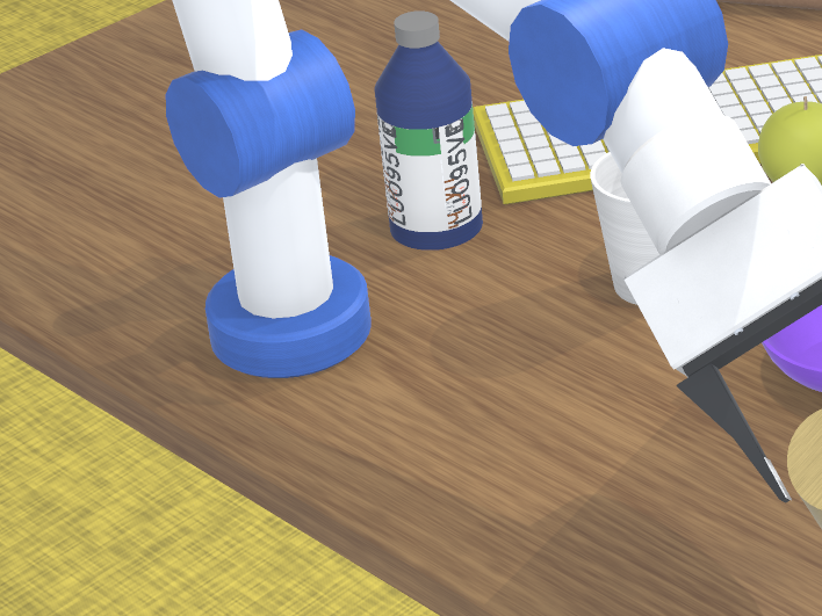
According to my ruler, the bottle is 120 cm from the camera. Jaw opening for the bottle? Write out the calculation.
Depth: about 120.0 cm, as given
Edges: (379, 134), (474, 126)
Apparent size = sqrt((474 - 379)^2 + (134 - 126)^2) = 95 px
Focal length: about 2400 px
True size = depth * apparent size / focal length = 120.0 * 95 / 2400 = 4.8 cm
